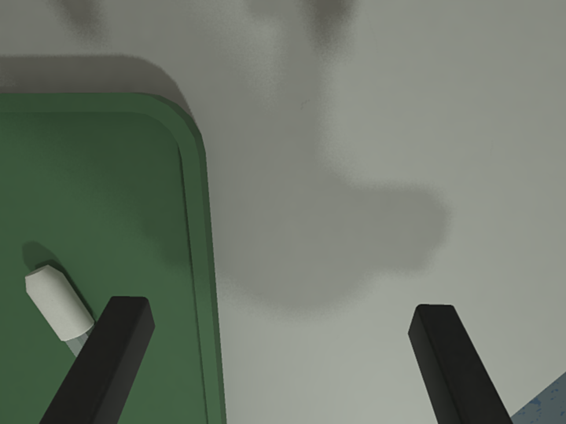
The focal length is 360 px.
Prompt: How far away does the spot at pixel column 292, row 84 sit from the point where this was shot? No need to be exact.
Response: Approx. 13 centimetres.

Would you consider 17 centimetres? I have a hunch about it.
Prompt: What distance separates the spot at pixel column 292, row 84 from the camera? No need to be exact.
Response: Approx. 13 centimetres.

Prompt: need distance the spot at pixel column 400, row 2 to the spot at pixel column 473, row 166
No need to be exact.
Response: Approx. 7 centimetres.

